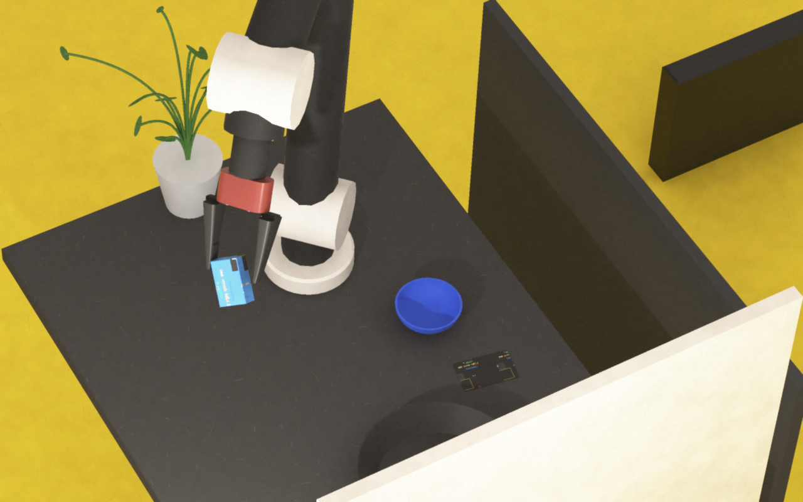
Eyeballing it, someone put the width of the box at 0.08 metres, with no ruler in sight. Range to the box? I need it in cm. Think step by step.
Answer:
Physical size ≈ 4.7 cm
Opposite edges: (215, 284), (249, 277)
Size in the image = √((249 − 215)² + (284 − 277)²) = 35 px
Focal length ≈ 2920 px
Distance = focal length × physical size ÷ size in the image = 2920 × 4.7 ÷ 35 = 392.1 cm
